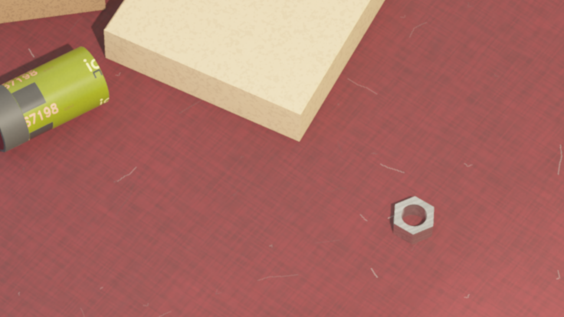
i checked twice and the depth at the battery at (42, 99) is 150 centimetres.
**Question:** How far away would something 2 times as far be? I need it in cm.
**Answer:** 300 centimetres.

